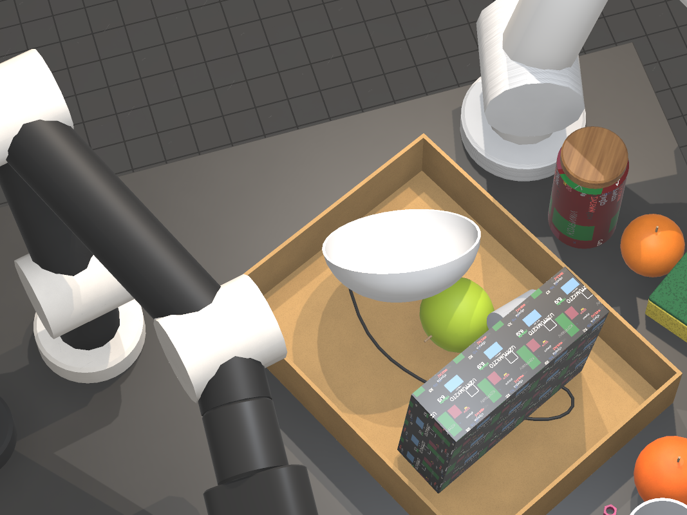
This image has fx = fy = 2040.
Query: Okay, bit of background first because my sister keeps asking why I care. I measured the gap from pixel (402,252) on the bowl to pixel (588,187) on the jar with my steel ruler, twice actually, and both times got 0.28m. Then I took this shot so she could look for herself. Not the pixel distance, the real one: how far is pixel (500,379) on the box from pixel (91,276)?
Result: 0.55m
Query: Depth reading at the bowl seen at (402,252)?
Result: 2.88m
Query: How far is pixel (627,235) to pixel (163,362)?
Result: 0.68m
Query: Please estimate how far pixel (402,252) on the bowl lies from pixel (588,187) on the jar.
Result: 0.28m
